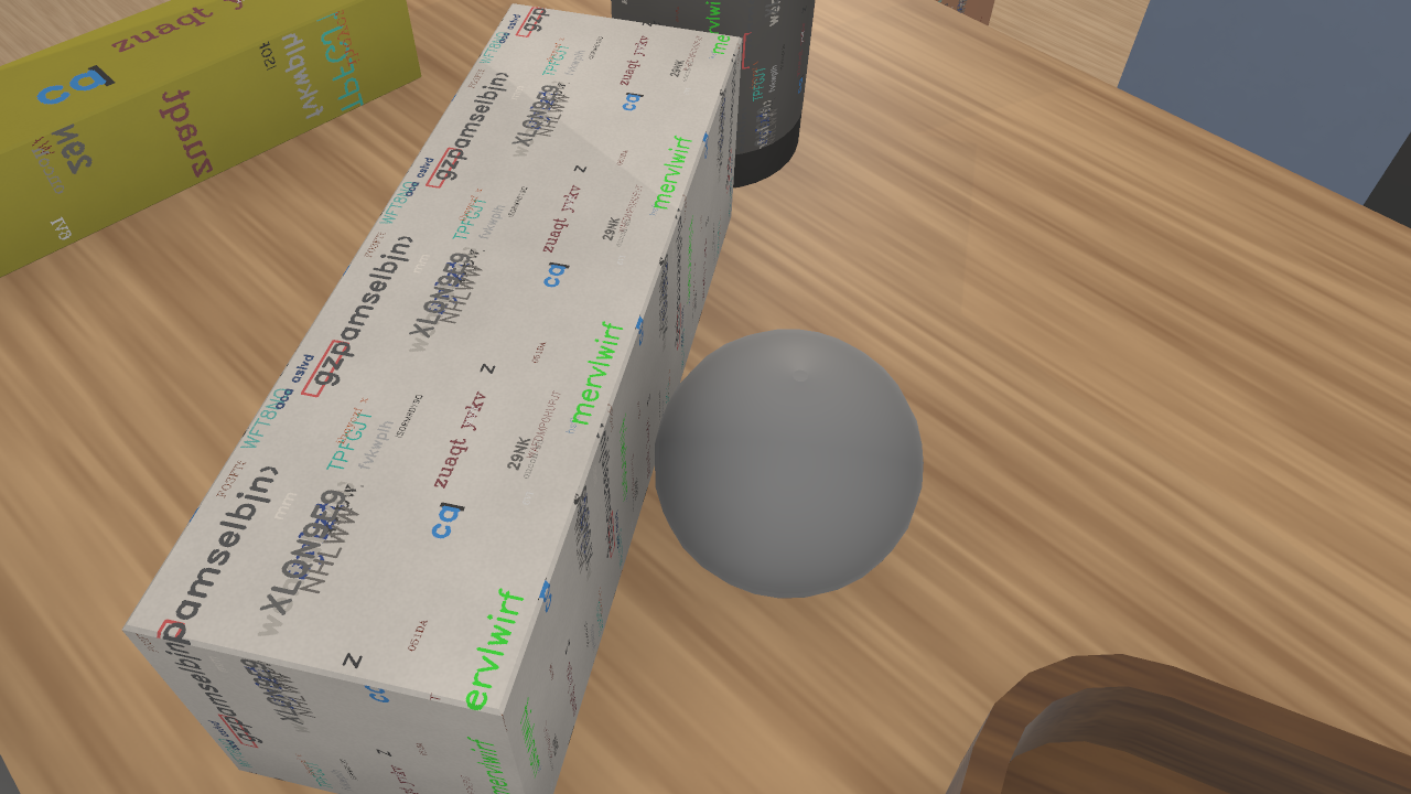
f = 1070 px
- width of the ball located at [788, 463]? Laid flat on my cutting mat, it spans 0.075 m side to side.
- 0.075 m.
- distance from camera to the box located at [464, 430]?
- 0.267 m.
